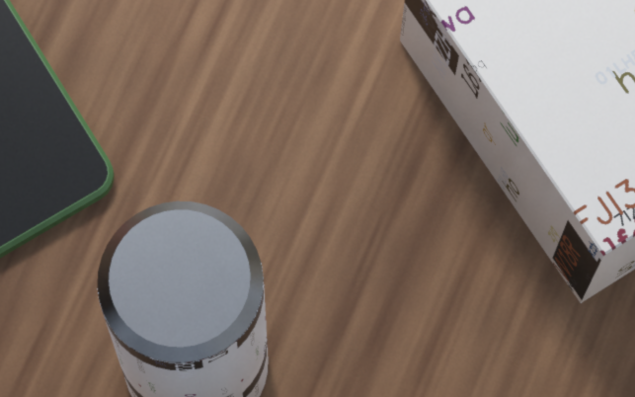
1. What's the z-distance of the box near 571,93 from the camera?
Looks like 837 millimeters.
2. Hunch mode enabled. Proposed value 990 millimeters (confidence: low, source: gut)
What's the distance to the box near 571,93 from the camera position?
837 millimeters, roughly.
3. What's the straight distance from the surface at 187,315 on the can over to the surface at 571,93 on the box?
About 174 millimeters.
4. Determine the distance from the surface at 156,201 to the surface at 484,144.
That's roughly 126 millimeters.
